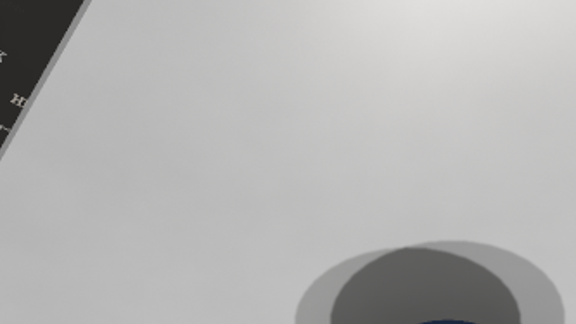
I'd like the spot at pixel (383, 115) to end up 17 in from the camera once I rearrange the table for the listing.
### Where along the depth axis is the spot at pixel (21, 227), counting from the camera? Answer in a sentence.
Its depth is about 13.7 in.

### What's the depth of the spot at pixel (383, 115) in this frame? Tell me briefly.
11.8 in or so.

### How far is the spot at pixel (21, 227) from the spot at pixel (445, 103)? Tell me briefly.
Looks like 6.6 in.

